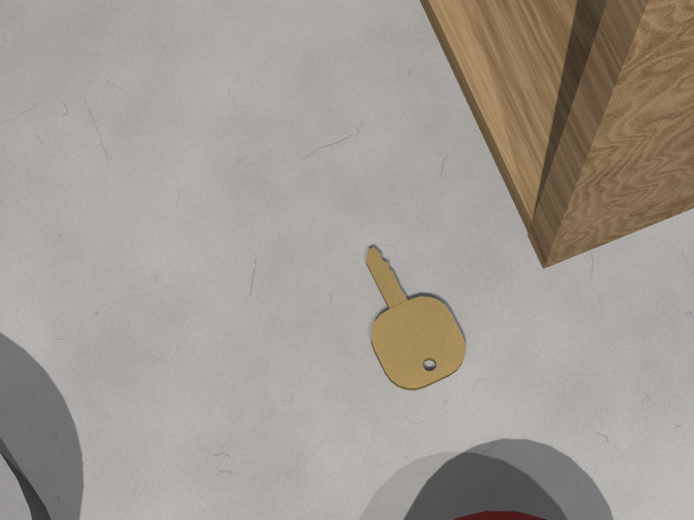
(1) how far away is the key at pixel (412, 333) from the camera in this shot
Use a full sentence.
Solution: Along the camera's viewing axis, the key at pixel (412, 333) is 52.4 cm out.
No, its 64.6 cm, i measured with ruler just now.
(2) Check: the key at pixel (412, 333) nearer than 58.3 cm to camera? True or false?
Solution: False.
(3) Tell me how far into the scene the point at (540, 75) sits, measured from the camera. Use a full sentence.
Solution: The distance from the camera to the point at (540, 75) is 66.4 cm.
